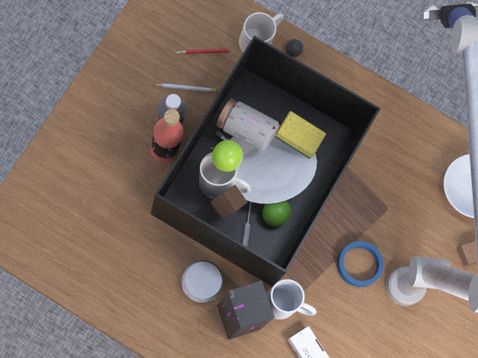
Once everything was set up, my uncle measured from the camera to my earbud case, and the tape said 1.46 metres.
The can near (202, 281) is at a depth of 2.2 metres.
